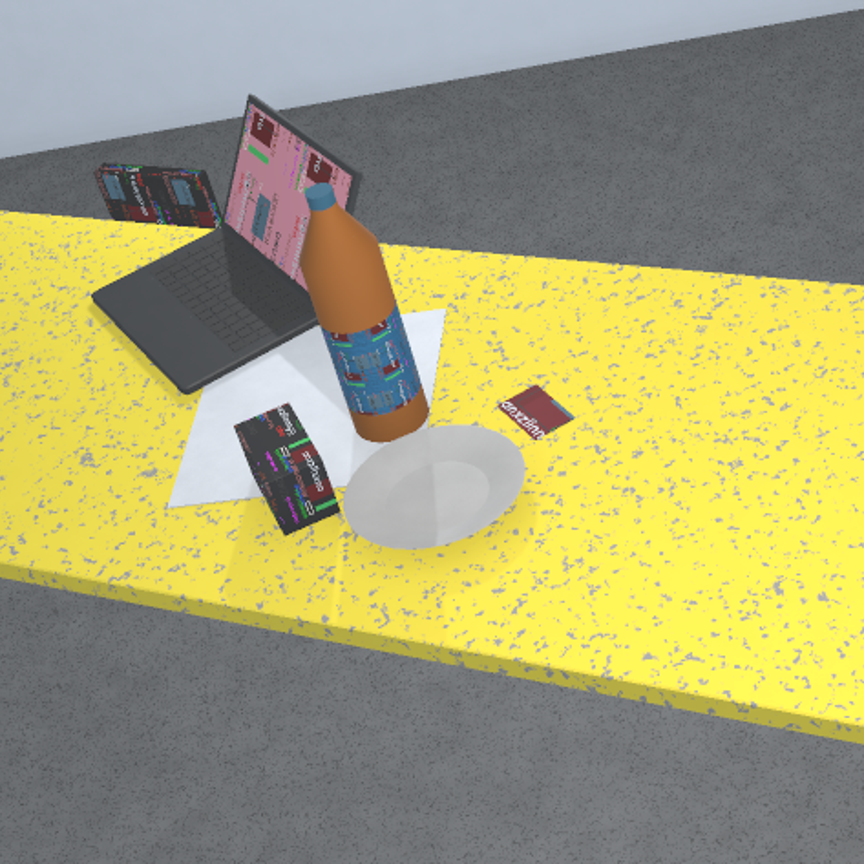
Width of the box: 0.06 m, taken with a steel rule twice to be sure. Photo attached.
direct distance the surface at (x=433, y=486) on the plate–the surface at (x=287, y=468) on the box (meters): 0.13
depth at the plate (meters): 1.77
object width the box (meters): 0.06
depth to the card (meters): 1.83
